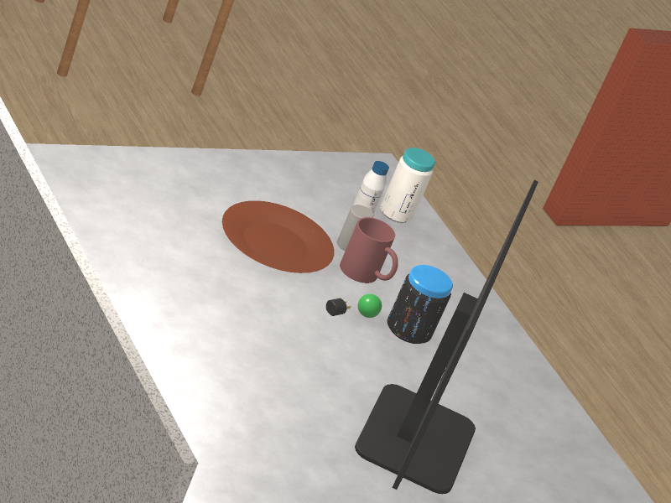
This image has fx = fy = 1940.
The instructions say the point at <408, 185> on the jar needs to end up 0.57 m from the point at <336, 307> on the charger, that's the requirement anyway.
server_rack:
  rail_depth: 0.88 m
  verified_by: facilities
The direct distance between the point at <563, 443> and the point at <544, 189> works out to 2.26 m.
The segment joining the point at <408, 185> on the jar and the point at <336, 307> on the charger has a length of 0.39 m.
